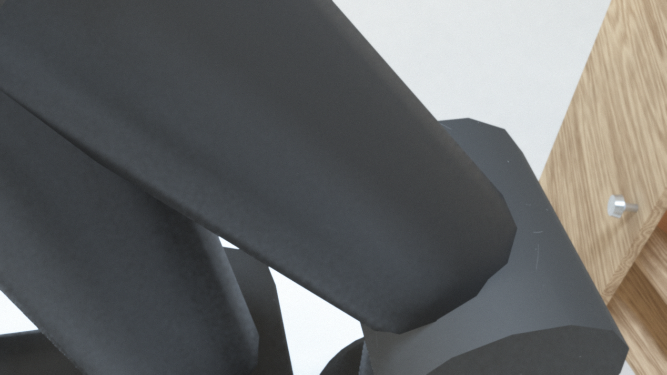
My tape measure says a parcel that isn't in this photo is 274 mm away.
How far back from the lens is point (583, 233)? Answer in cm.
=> 97.7 cm
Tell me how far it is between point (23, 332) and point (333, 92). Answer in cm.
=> 17 cm
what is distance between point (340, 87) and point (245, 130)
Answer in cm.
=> 2 cm
